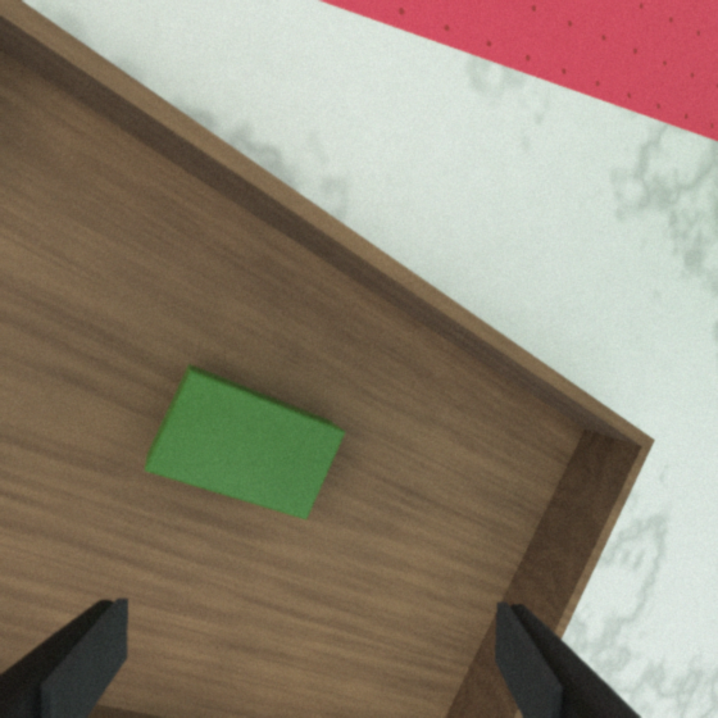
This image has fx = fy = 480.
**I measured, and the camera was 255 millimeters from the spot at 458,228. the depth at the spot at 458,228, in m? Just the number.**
0.255

